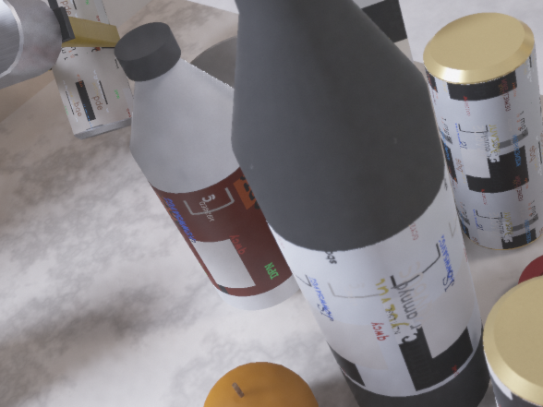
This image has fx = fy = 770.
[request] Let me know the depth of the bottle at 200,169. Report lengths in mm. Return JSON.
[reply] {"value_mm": 391}
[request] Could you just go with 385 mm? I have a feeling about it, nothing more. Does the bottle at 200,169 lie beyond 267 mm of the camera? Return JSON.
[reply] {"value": true}
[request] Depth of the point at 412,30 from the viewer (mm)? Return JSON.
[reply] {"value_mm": 1658}
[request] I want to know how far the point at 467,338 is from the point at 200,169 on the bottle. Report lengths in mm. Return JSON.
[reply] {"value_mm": 155}
